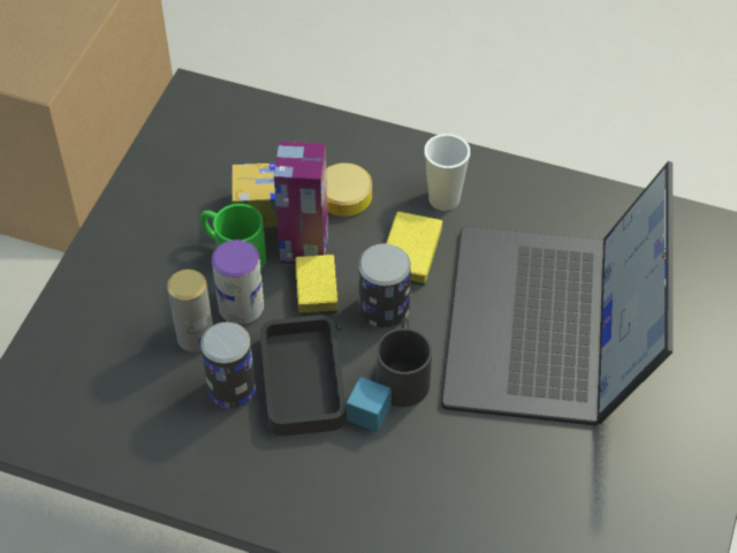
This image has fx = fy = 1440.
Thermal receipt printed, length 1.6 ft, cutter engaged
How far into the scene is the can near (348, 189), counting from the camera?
7.2 ft
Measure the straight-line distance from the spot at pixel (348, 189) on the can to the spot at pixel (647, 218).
1.5 ft
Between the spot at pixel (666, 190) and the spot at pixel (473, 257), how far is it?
1 ft
